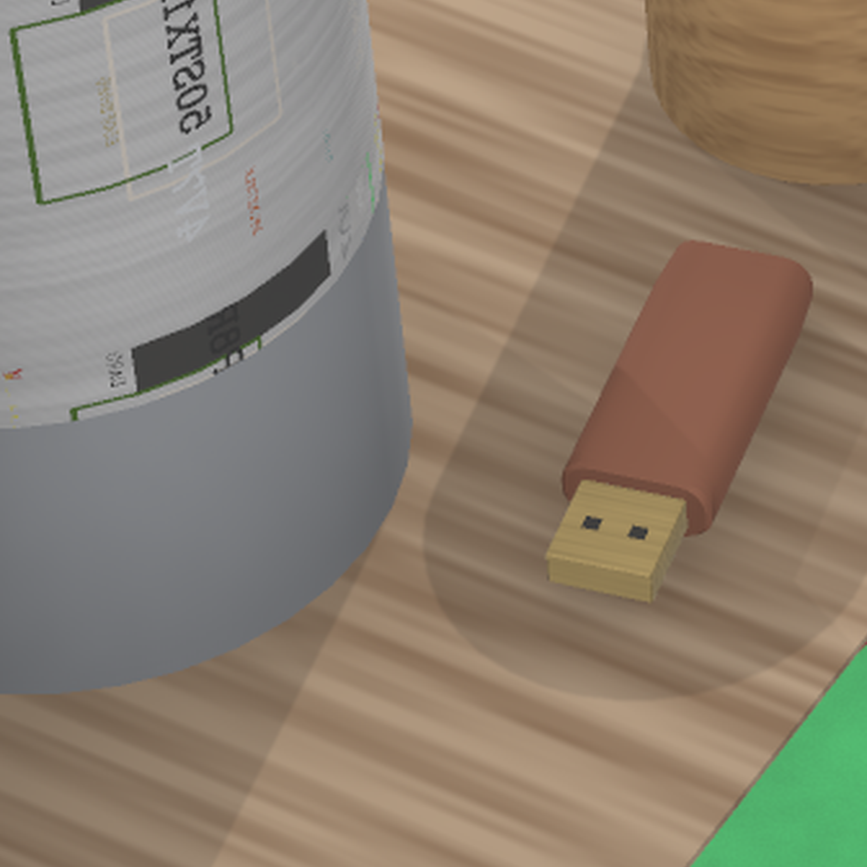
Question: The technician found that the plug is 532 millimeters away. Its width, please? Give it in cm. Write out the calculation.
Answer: Depth ~ 53.2 cm (your figure)
Edge pixels: (605, 389), (743, 454)
Span in pixels = sqrt((743 - 605)**2 + (454 - 389)**2) = 153 px
Focal length ~ 6750 px
True span = depth * span in pixels / focal length = 53.2 * 153 / 6750 = 1.2 cm
